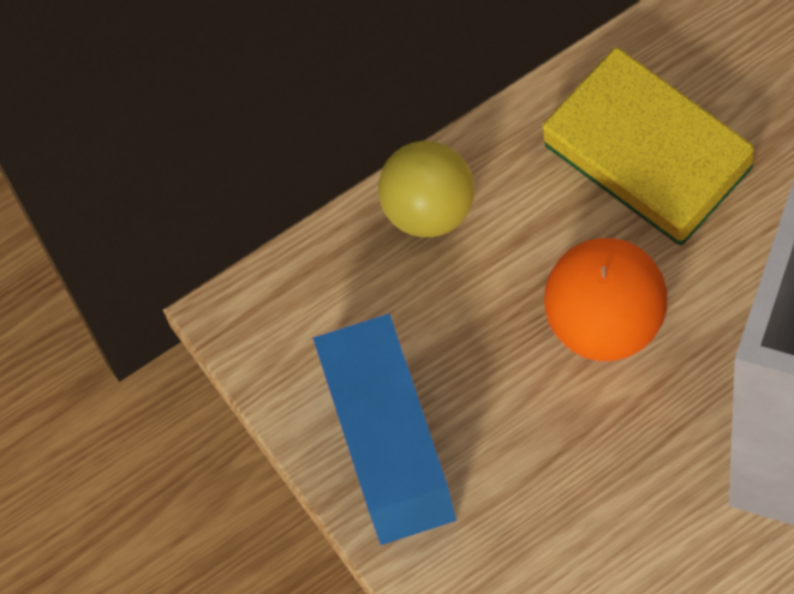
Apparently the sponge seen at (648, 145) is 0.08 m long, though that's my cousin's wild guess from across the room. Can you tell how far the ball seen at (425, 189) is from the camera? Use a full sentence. The scene depth at the ball seen at (425, 189) is 1.5 m.
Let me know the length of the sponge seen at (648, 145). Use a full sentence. The true length of the sponge seen at (648, 145), not its pixel size, is 0.11 m.
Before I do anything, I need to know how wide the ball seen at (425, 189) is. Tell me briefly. Measured across, the ball seen at (425, 189) comes to 0.06 m.
